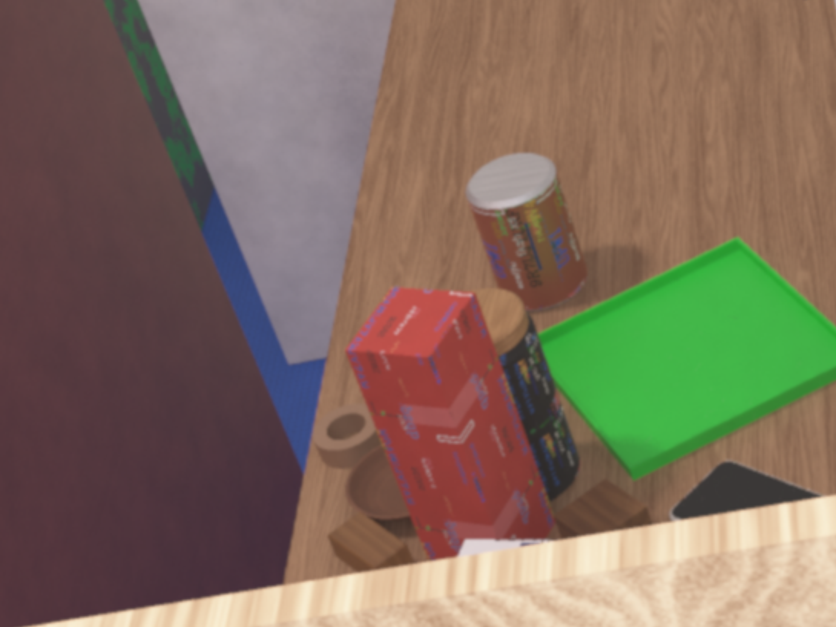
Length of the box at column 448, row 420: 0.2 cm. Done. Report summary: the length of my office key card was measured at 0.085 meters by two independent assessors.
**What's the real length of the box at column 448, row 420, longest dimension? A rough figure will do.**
I think there's been a mix-up: it looks like 0.2 meters, not 0.2 cm.

